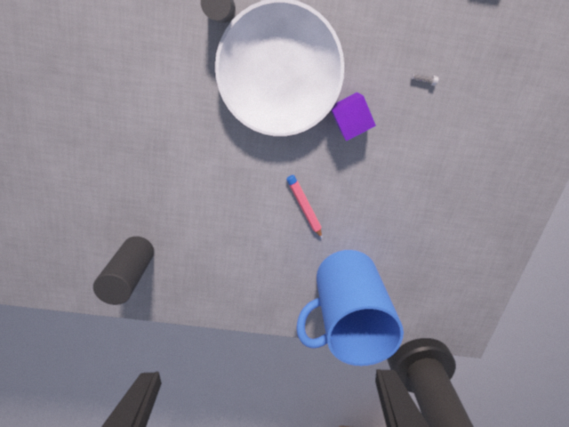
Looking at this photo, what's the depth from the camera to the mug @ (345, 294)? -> About 0.4m.
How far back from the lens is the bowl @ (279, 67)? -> About 0.385m.
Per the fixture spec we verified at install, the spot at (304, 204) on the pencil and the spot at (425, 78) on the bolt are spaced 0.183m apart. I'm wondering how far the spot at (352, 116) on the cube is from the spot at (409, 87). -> About 0.076m.
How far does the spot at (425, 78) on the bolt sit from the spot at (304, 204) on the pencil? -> 0.183m.
